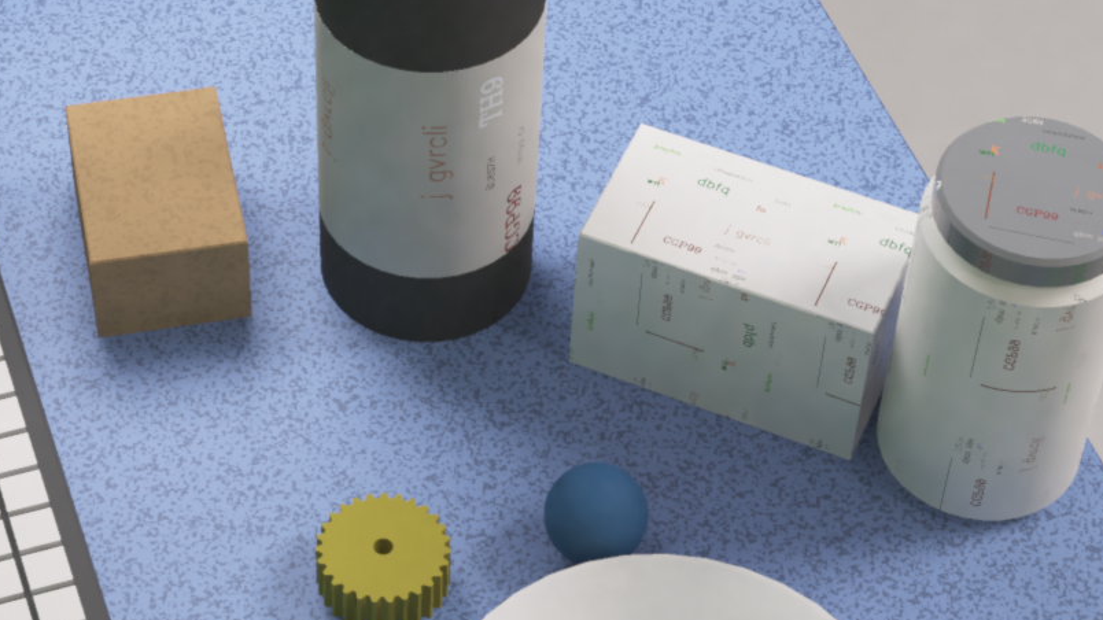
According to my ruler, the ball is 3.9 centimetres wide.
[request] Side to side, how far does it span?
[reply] 3.9 centimetres
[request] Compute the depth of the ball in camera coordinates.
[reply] It's 114.7 centimetres away.
